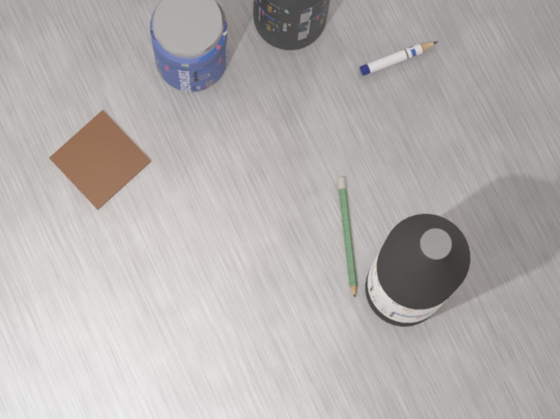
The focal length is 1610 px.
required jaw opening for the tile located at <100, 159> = 0.08m
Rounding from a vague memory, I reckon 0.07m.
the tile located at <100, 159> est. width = 0.08m
